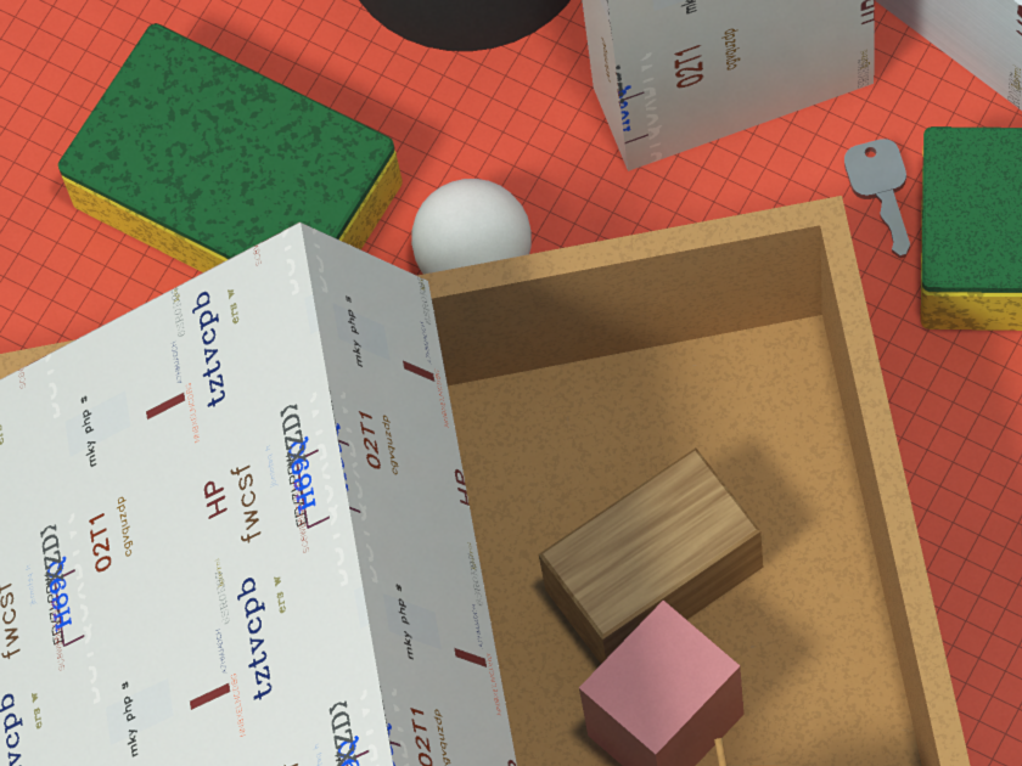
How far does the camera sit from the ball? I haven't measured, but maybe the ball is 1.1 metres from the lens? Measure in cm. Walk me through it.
Real span ~ 3.7 cm
Endpoints: (412, 232), (523, 211)
Span in the image = sqrt((523 - 412)**2 + (232 - 211)**2) = 113 px
Focal length ~ 4330 px
Depth = focal length * real span / span in the image = 4330 * 3.7 / 113 = 141.8 cm
